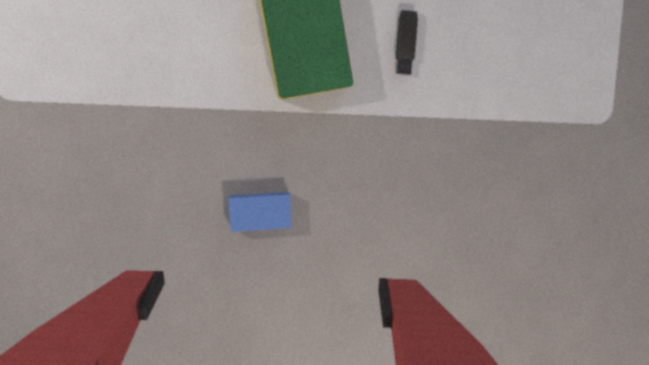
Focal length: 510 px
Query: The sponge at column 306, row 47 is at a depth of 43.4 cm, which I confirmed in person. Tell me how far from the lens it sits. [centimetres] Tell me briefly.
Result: 43.4 cm, going by the figure you gave.
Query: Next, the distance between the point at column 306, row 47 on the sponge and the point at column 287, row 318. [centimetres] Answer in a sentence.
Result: I get 25.1 cm.
